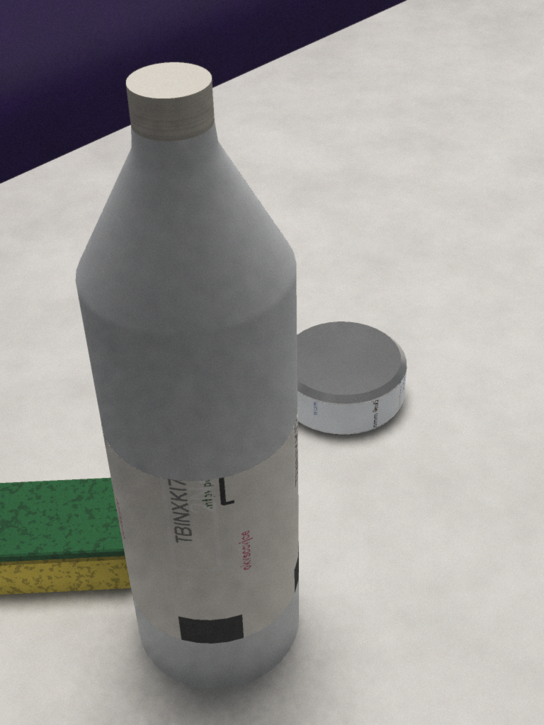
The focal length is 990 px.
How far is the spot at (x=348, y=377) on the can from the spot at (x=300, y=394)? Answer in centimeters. It comes to 3.3 centimeters.
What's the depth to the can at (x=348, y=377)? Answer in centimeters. Depth: 64.5 centimeters.
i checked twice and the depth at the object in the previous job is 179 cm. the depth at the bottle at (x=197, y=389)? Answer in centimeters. About 38.1 centimeters from the camera.
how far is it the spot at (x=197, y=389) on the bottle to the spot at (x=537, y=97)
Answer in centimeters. ~77.8 centimeters
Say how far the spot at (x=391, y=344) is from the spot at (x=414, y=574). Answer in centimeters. Estimated: 16.9 centimeters.
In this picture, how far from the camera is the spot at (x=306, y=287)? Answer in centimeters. It's roughly 78.3 centimeters from the lens.
